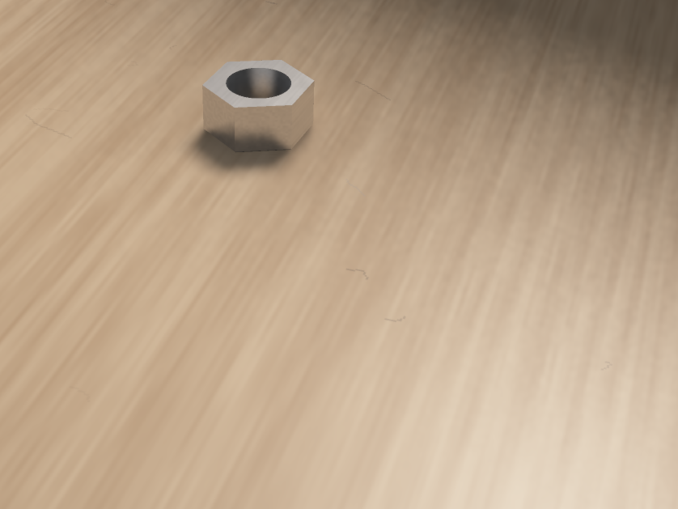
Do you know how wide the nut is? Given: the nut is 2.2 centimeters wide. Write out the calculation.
True size ≈ 2.2 cm, as given
There's nothing to calculate: the width is 2.2 cm.
